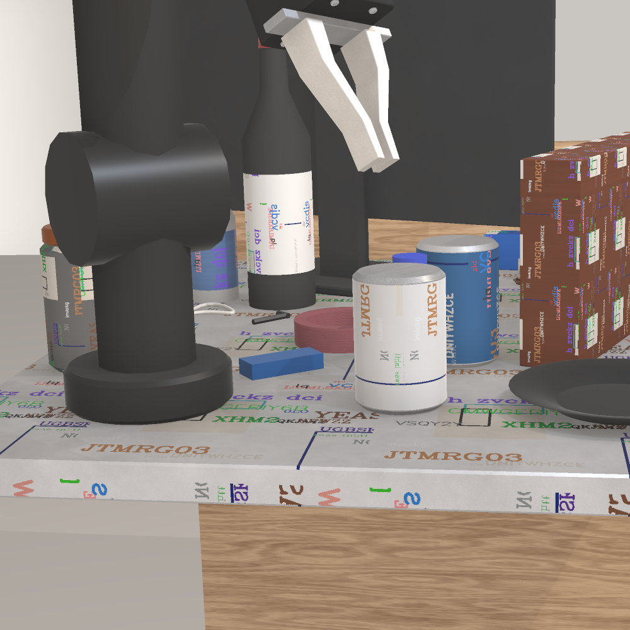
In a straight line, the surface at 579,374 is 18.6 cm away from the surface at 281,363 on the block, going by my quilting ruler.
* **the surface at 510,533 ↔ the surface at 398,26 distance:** 53.5 cm.
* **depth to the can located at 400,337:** 68.3 cm.
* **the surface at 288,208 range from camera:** 96.1 cm.
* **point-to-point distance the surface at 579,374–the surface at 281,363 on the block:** 18.6 cm.
